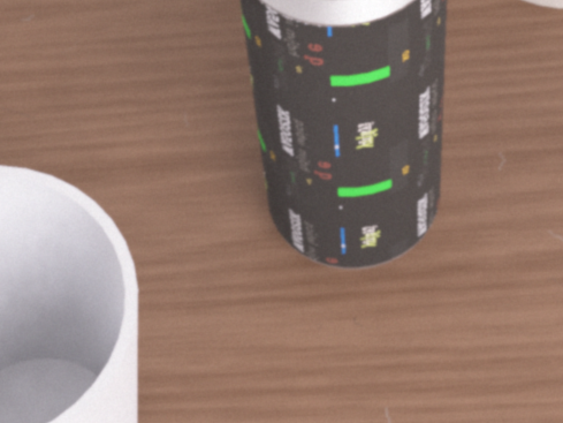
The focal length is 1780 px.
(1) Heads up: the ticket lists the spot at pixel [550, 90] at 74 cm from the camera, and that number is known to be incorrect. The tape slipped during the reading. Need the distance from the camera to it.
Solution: 57.2 cm
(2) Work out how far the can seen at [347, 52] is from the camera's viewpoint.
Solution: 44.1 cm
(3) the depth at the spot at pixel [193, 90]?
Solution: 58.1 cm
